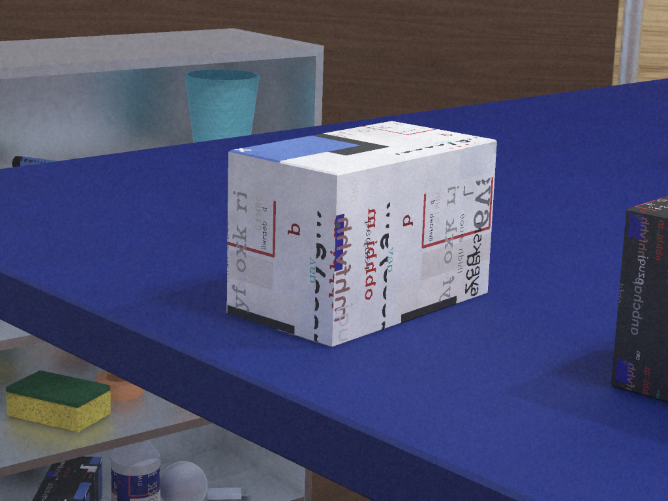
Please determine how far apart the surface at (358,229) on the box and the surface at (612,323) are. Roughly 14 cm.
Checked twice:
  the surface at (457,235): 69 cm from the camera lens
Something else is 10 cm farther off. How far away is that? 79 cm.
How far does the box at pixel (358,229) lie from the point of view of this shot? Roughly 63.1 cm.
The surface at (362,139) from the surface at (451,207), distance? Roughly 5.5 cm.
